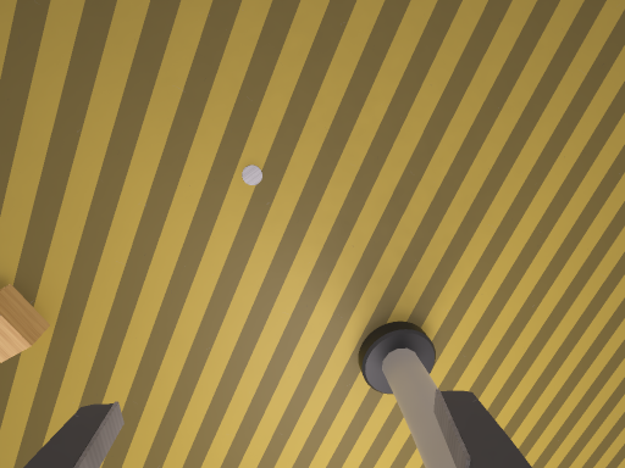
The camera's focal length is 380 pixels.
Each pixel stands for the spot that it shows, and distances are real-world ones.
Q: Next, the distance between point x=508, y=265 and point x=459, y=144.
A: Around 16 cm
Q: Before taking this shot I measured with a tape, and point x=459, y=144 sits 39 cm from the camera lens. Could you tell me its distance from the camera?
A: 39 cm
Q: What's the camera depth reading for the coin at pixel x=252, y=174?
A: Around 36.5 cm
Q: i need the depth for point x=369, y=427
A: Around 49.4 cm
